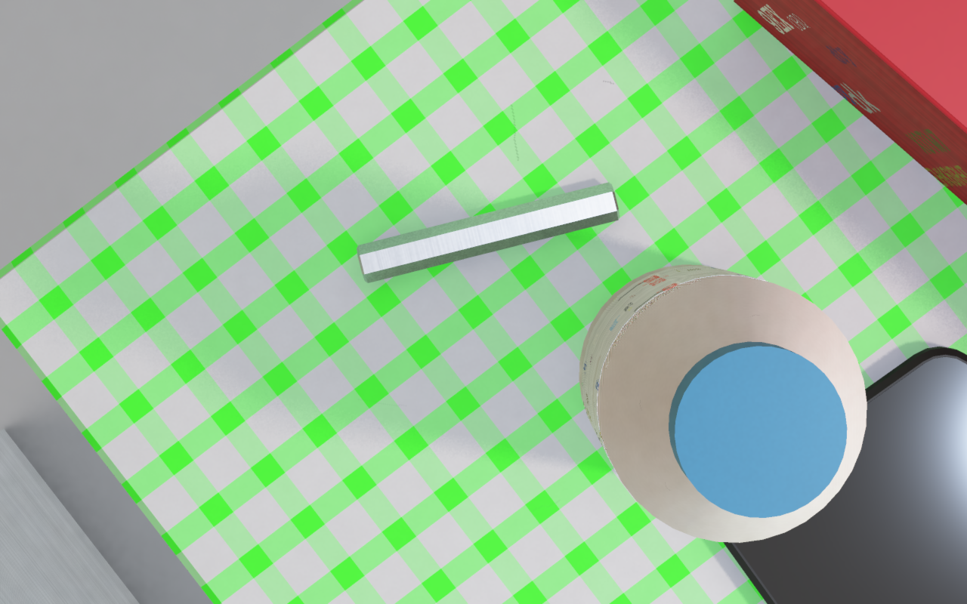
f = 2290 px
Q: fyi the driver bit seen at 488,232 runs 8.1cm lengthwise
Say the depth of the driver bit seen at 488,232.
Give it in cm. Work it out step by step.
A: True size ≈ 8.1 cm, as given
Edge pixels: (359, 265), (616, 200)
Apparent size = √((616 − 359)² + (265 − 200)²) = 265 px
Depth = focal length × true size / apparent size = 2290 × 8.1 / 265 = 70.0 cm
